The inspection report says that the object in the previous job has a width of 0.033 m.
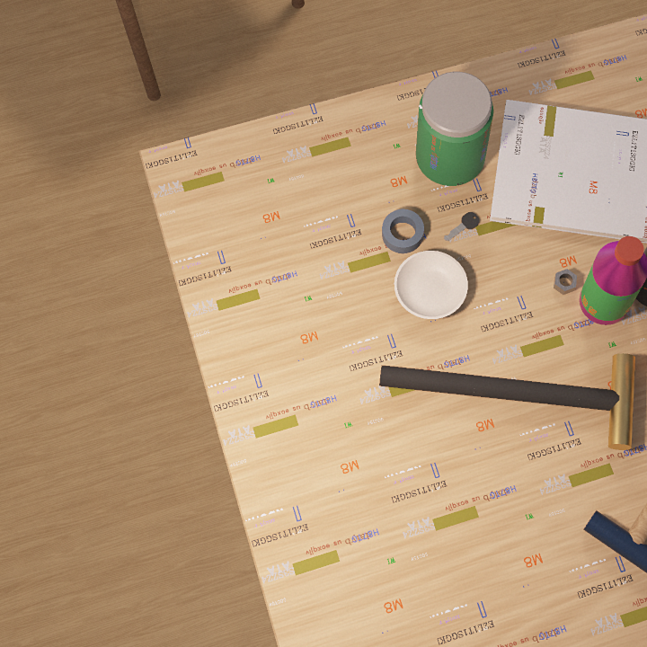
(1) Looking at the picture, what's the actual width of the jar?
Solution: 0.08 m
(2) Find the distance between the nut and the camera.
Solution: 1.51 m
